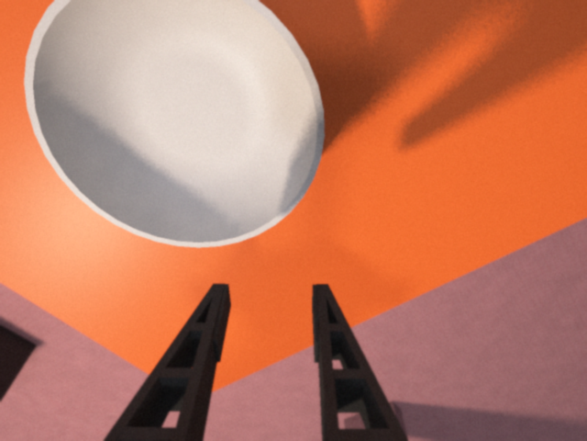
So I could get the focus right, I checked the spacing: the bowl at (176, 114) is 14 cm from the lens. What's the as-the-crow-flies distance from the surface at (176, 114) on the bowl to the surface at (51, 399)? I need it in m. Straight-line distance, the surface at (176, 114) on the bowl to the surface at (51, 399): 1.355 m.
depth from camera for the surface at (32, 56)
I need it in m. The camera is separated from the surface at (32, 56) by 0.11 m.
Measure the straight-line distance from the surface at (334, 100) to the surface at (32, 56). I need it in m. The surface at (334, 100) and the surface at (32, 56) are 0.094 m apart.
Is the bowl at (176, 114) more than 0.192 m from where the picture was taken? no
